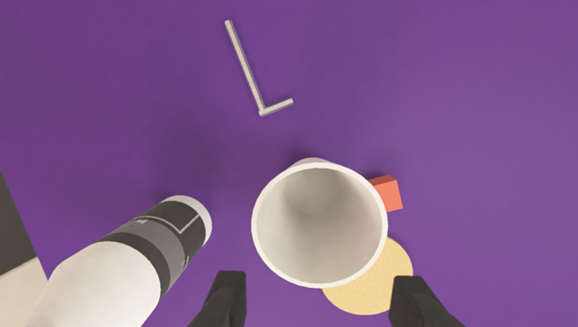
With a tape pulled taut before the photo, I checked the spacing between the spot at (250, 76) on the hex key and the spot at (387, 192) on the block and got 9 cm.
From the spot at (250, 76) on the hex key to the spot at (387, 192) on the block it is 9 cm.
